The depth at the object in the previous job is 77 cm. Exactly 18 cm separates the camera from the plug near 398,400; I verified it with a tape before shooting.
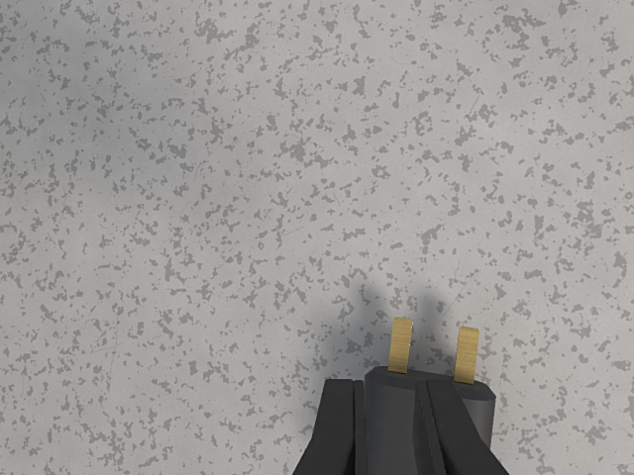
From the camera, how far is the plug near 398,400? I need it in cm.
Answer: 18 cm
